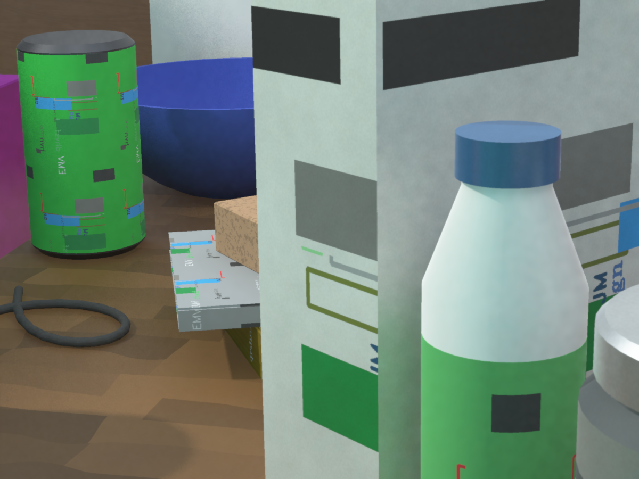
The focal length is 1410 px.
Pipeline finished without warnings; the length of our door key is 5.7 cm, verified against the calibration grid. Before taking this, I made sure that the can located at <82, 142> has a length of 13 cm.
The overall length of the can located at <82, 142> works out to 13 cm.
